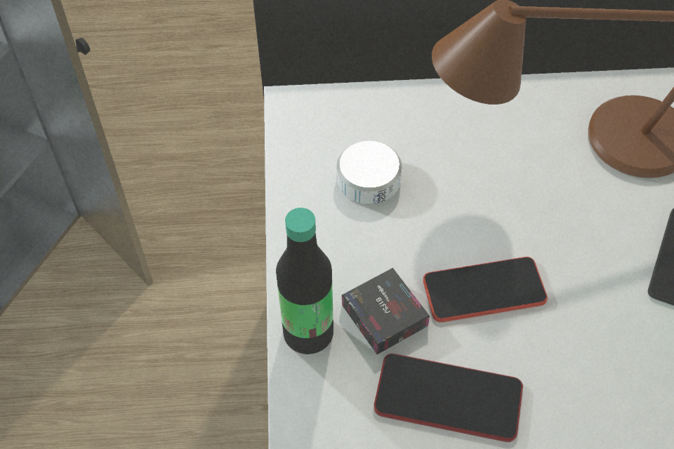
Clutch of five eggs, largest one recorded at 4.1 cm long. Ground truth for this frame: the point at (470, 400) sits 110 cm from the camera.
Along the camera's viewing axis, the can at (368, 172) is 126.1 cm out.
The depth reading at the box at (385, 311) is 114.9 cm.
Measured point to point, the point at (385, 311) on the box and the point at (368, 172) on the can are 21.1 cm apart.
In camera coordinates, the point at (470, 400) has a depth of 110 cm.
